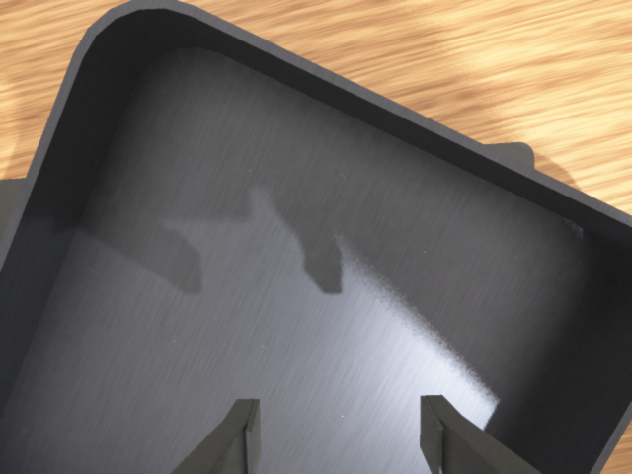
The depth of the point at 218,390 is 0.26 m.
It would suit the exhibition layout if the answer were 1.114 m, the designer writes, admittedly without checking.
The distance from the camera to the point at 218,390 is 0.26 m.
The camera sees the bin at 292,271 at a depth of 0.251 m.
